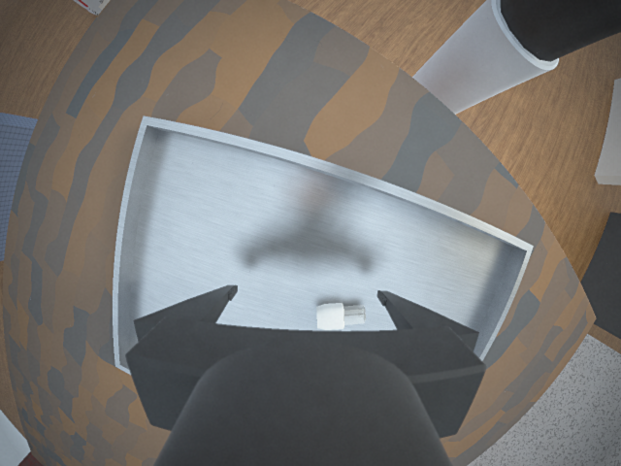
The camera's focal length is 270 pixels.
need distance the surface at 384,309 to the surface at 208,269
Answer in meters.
around 0.131 meters
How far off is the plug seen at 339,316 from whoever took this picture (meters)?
around 0.172 meters
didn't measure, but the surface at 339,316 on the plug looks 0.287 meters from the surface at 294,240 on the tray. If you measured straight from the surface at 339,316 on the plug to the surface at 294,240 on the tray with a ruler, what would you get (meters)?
around 0.059 meters
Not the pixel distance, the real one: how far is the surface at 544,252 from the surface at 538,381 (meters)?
around 0.178 meters
